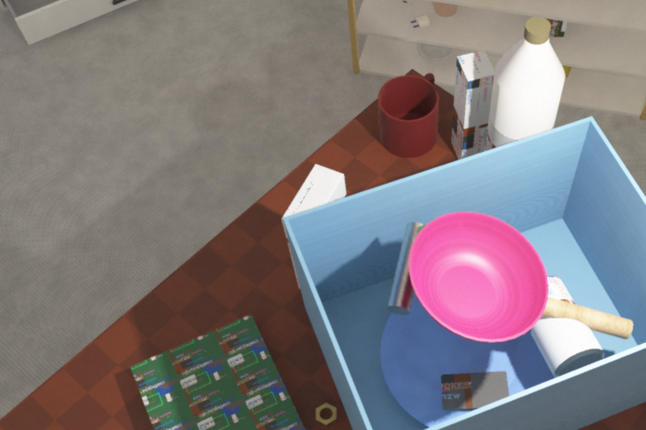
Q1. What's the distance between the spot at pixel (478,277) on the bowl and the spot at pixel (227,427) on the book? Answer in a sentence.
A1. My estimate is 36.5 centimeters.

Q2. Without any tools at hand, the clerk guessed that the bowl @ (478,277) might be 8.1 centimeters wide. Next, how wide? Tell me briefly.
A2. Probably around 16.5 centimeters.

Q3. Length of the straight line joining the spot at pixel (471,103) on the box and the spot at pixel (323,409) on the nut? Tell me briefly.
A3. roughly 46.2 centimeters

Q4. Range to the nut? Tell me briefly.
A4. 104.9 centimeters.

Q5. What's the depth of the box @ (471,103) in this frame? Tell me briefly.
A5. About 113.2 centimeters from the camera.

